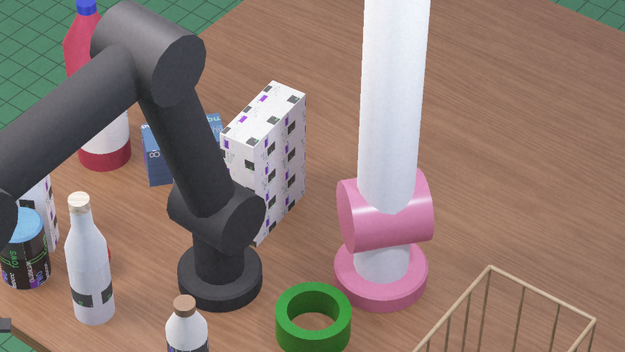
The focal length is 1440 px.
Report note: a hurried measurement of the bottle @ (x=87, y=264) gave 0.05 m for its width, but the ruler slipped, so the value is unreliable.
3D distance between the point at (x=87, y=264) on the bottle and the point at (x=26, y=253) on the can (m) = 0.13
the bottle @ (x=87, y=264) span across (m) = 0.06
